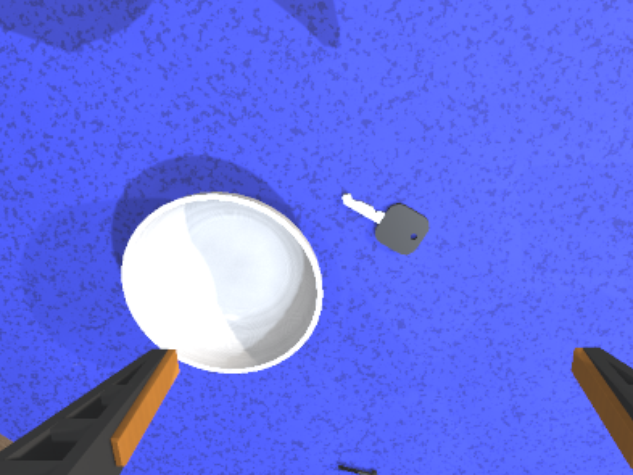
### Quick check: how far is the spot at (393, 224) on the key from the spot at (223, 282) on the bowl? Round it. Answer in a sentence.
I get 0.11 m.

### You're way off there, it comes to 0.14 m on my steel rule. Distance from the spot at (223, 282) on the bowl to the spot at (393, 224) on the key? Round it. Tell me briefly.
Straight line: 0.14 m.

